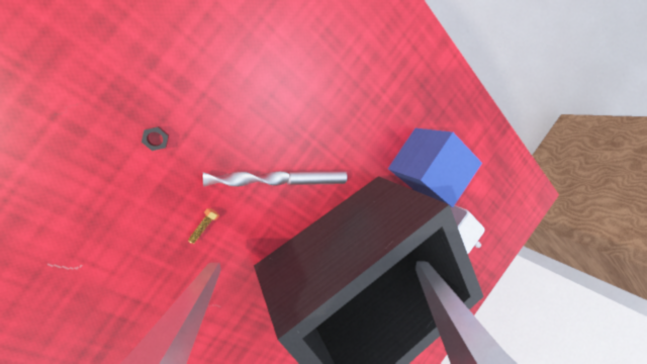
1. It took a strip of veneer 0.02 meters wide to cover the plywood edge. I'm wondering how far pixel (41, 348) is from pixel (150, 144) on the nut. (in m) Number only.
0.11
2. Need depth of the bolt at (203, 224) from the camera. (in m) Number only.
0.148
